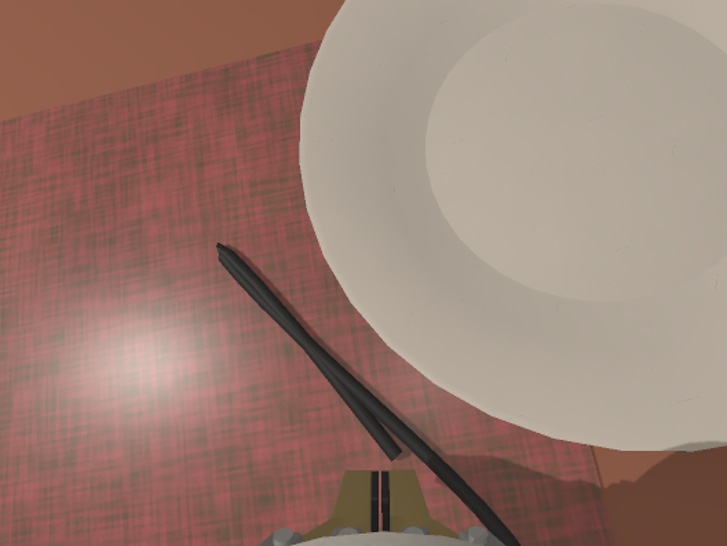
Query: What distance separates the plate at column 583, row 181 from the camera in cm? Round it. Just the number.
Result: 17
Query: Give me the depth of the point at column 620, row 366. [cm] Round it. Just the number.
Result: 14
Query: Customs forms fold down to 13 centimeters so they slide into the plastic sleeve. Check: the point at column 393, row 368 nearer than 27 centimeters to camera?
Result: Yes.
